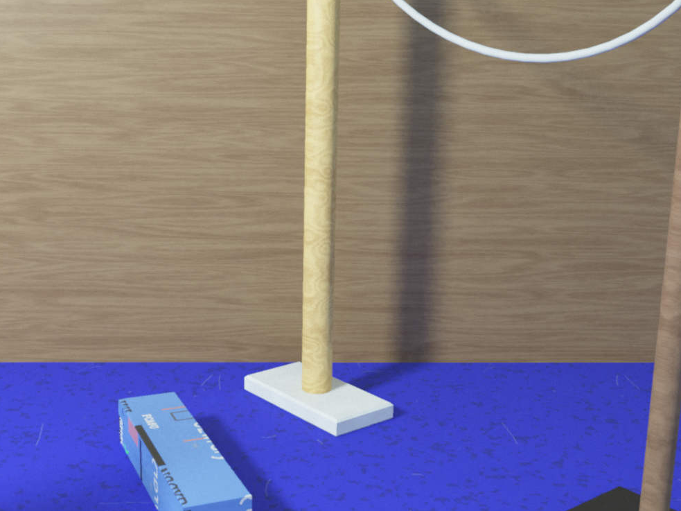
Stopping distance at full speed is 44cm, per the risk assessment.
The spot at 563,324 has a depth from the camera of 102.9cm.
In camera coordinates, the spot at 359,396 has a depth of 90.2cm.
